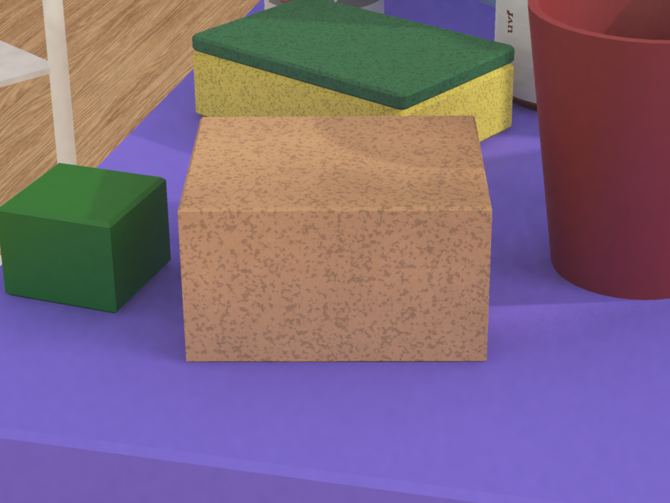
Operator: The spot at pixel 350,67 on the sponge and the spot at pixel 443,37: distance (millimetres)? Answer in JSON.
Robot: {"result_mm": 48}
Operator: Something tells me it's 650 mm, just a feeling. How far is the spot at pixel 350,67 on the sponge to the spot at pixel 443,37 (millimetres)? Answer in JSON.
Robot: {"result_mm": 48}
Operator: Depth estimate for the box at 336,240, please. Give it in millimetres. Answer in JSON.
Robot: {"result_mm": 422}
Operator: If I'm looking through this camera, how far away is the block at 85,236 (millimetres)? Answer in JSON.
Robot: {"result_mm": 457}
